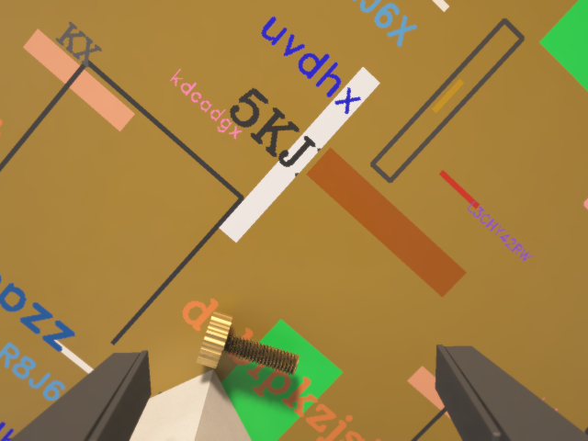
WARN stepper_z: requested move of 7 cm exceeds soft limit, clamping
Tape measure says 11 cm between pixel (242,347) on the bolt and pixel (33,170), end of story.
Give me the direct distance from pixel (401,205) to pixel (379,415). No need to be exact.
I get 9 cm.

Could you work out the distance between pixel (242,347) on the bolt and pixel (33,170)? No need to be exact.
It comes to 11 cm.

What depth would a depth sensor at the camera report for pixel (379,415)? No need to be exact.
That's 24 cm.

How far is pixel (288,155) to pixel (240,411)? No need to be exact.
Straight line: 11 cm.

